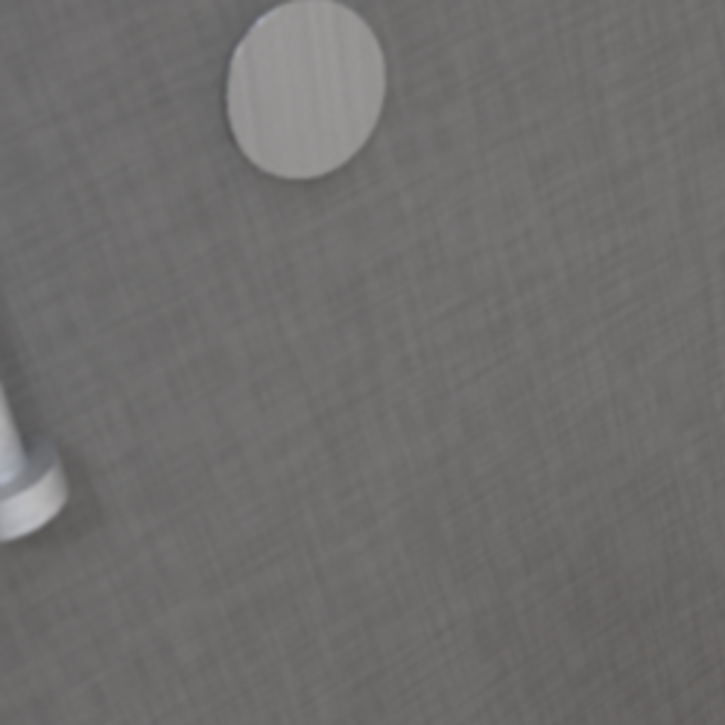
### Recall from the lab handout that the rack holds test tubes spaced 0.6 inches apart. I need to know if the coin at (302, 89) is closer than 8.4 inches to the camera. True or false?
True

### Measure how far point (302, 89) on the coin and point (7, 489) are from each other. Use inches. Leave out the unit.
2.5

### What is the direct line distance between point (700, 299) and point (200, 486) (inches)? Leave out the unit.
3.6

